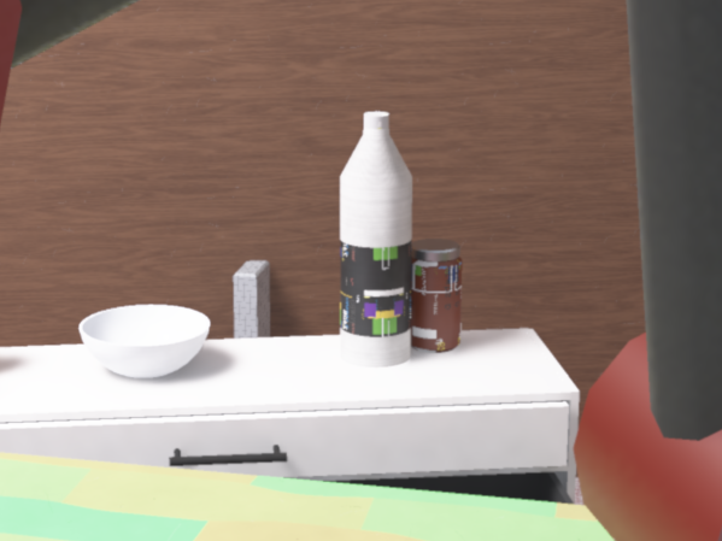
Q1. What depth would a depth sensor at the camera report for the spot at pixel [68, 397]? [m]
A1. 1.924 m

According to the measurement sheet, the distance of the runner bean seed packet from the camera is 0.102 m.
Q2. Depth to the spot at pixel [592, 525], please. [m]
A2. 0.806 m

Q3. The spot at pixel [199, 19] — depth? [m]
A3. 2.557 m

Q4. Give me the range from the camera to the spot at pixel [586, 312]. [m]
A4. 2.782 m

